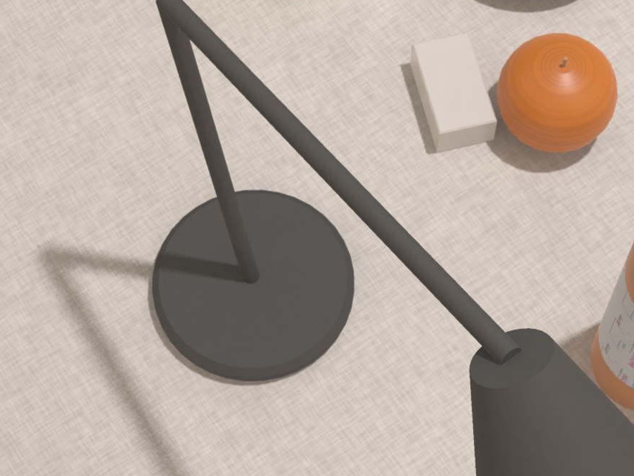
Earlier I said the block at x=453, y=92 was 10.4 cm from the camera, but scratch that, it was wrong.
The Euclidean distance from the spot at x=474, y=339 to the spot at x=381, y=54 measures 23.3 cm.
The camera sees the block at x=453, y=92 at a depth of 120.7 cm.
